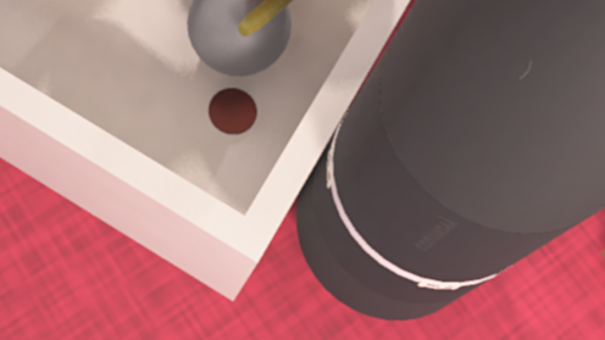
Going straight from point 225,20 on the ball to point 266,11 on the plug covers 2 cm.
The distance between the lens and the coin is 50.2 cm.
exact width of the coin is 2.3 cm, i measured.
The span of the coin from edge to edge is 2.3 cm.
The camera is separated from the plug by 46 cm.
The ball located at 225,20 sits 46.8 cm from the camera.
